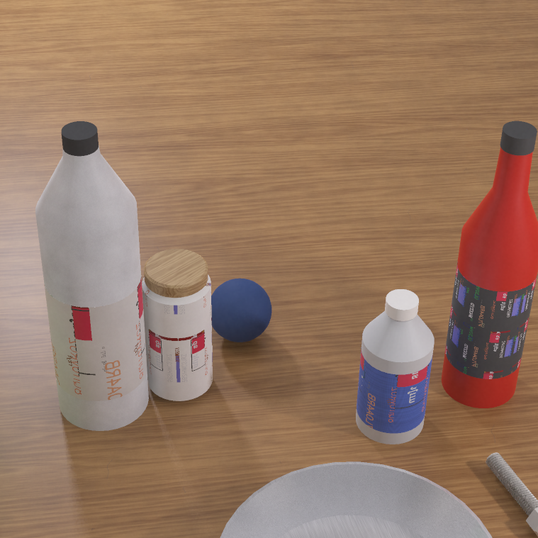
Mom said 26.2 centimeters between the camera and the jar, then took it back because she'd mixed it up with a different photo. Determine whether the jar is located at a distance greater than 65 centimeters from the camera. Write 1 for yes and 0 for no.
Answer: 1
